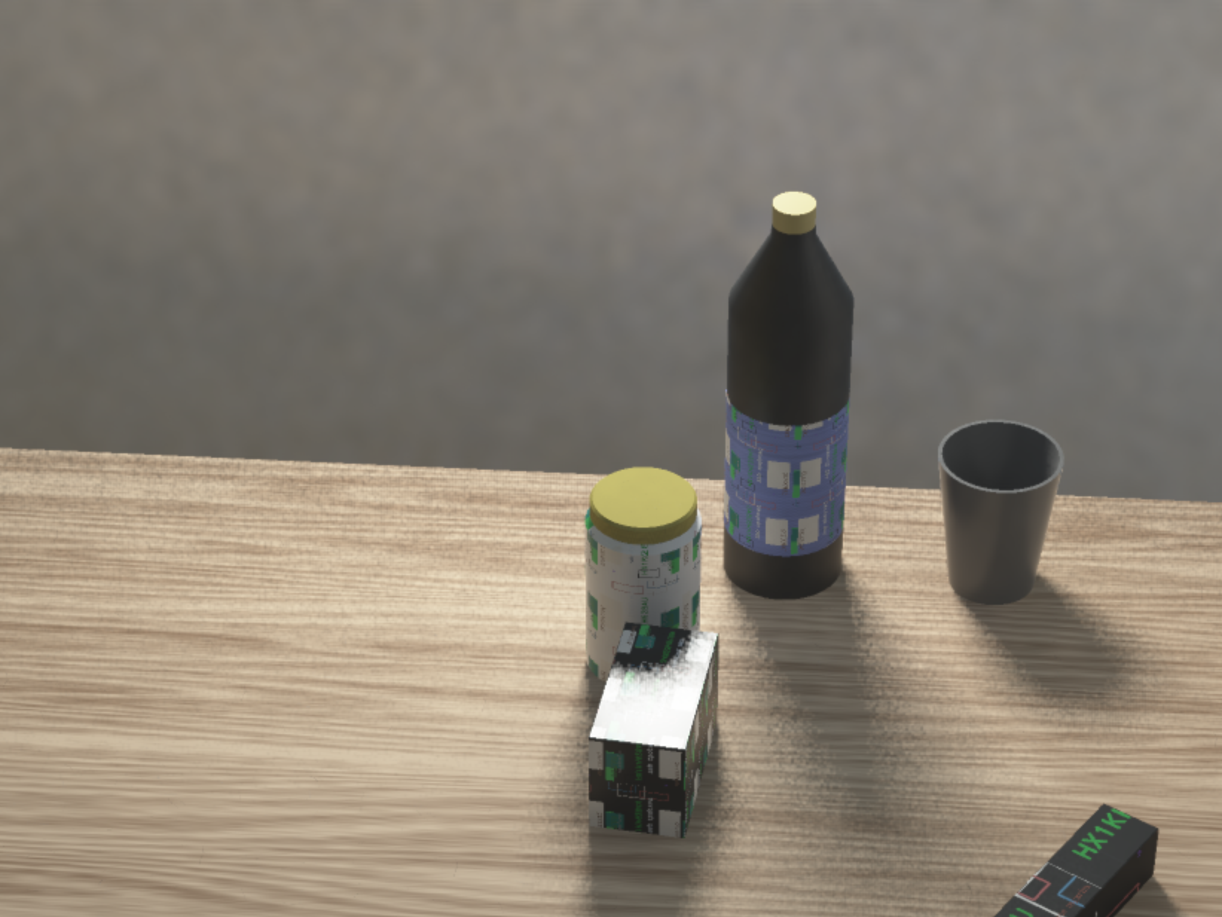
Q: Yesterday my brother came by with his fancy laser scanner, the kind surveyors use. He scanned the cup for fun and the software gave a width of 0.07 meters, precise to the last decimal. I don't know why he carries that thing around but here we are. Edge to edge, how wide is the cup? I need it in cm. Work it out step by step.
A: Actual size = 7.0 cm (given)
No estimate is needed, so the answer is 7.0 cm.
